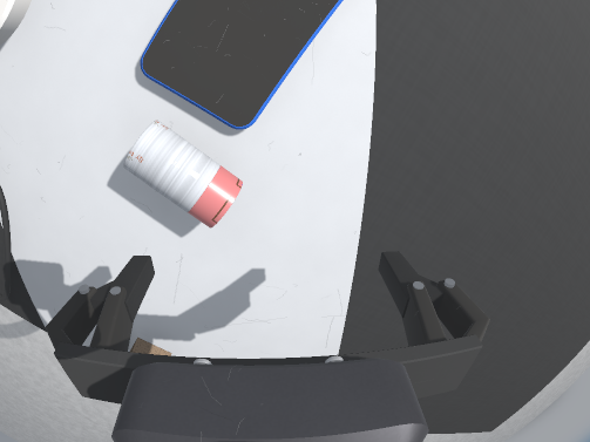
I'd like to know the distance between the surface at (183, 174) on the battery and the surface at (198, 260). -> 8.1 centimetres
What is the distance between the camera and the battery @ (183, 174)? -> 15.4 centimetres
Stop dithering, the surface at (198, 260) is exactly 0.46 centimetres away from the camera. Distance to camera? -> About 21.4 centimetres, going by the photo. Is 0.46 centimetres a typo?
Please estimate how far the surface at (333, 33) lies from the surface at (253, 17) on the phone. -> 4.6 centimetres
